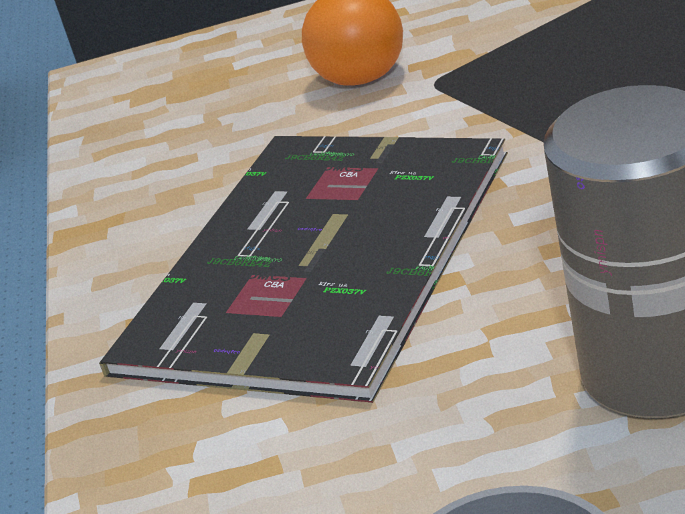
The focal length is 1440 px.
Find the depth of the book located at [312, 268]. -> 71 centimetres
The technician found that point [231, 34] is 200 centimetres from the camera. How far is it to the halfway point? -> 100 centimetres
